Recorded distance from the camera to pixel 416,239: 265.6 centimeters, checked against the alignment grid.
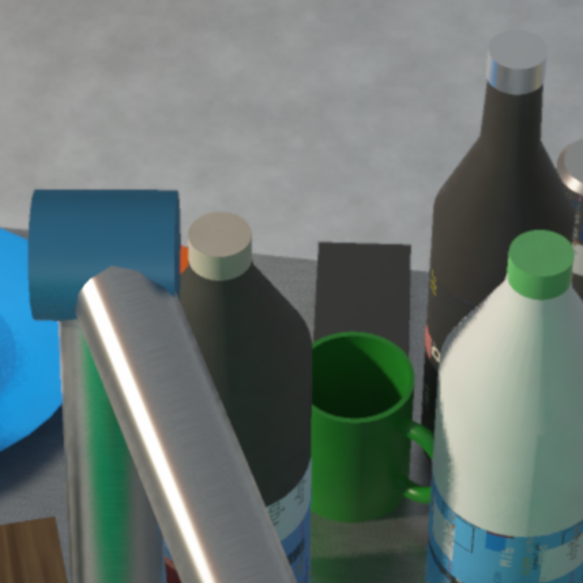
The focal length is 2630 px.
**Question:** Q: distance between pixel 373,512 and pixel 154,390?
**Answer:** approx. 48.6 centimeters

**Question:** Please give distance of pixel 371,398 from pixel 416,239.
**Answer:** approx. 113.4 centimeters

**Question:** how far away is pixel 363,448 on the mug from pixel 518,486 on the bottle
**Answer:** approx. 19.7 centimeters

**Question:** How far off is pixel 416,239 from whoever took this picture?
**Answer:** 265.6 centimeters

